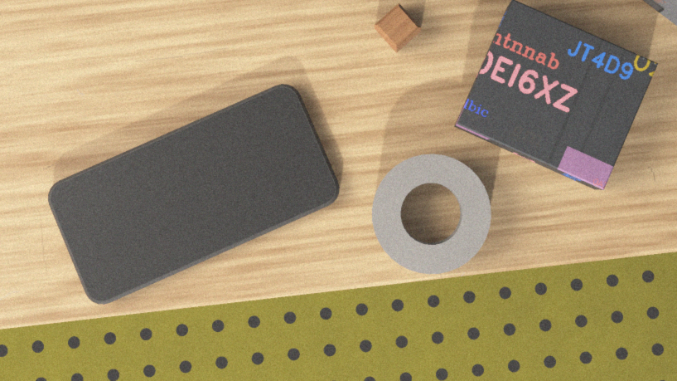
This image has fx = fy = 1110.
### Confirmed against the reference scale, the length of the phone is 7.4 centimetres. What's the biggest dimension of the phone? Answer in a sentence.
The stated value is 7.4 centimetres.

